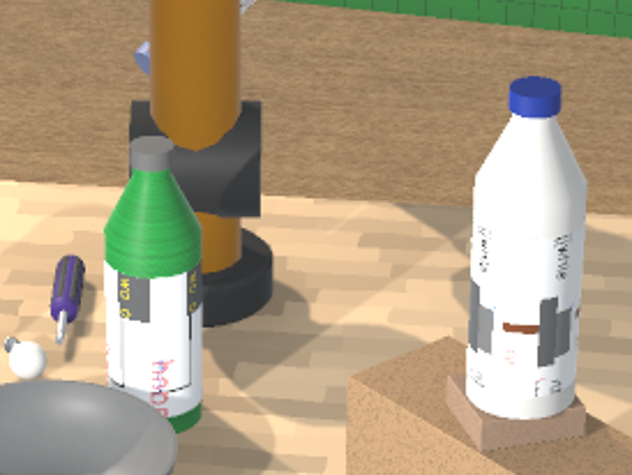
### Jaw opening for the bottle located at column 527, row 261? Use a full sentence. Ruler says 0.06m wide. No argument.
The width of the bottle located at column 527, row 261 is 0.06m.

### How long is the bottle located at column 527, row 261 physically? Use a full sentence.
The span of the bottle located at column 527, row 261 along its longest direction is 0.2m.

